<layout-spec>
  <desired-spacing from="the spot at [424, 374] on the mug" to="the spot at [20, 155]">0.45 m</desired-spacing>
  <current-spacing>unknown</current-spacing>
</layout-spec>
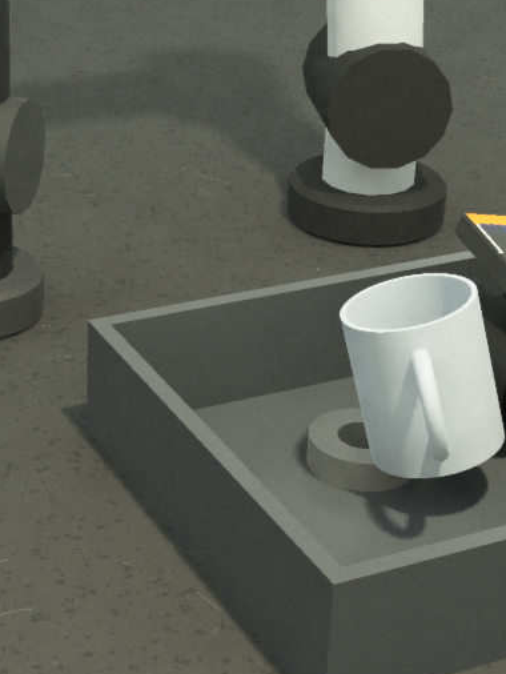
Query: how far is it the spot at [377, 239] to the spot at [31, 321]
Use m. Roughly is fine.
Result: 0.3 m
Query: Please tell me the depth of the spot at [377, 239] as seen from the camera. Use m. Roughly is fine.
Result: 1.34 m
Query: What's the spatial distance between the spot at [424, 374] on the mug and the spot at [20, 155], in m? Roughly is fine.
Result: 0.36 m
